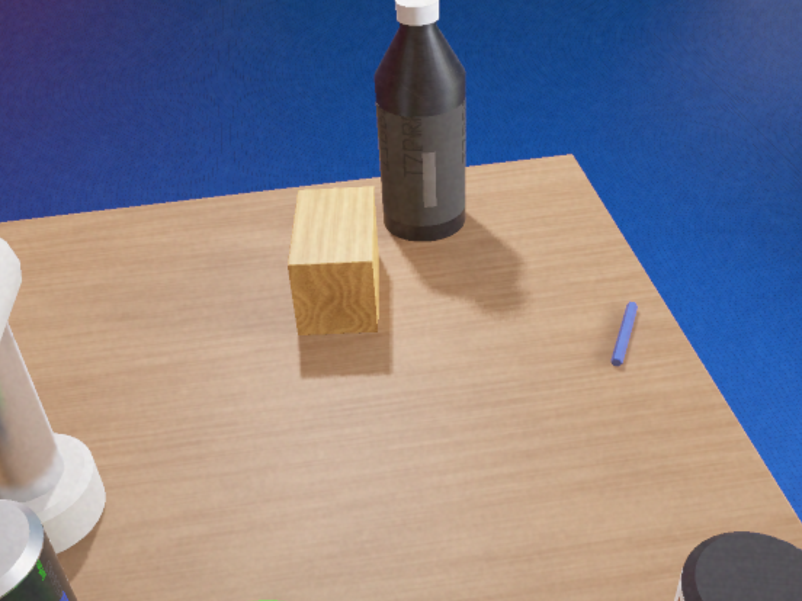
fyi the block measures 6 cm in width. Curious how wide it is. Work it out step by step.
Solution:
Real span: about 6.0 cm (as stated)
No estimate is needed, so the answer is 6.0 cm.
